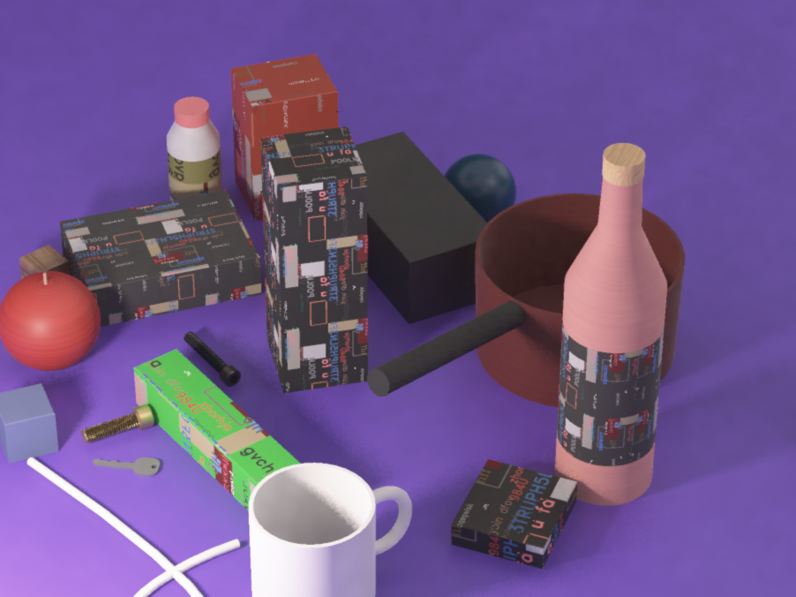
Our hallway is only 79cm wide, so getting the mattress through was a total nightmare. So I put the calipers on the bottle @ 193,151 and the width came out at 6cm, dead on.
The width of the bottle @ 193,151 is 6cm.
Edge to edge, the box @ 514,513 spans 10cm.
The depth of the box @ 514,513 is 266cm.
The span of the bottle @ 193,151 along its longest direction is 12cm.
